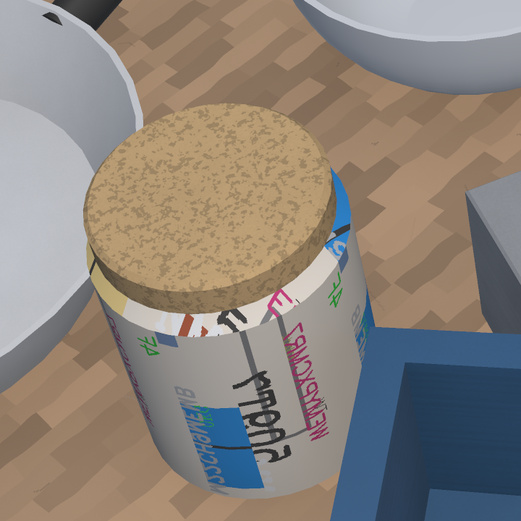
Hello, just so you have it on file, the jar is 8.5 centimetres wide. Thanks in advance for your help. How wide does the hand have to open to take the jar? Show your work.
Real size = 8.5 cm (your figure)
No estimate is needed, so the answer is 8.5 cm.
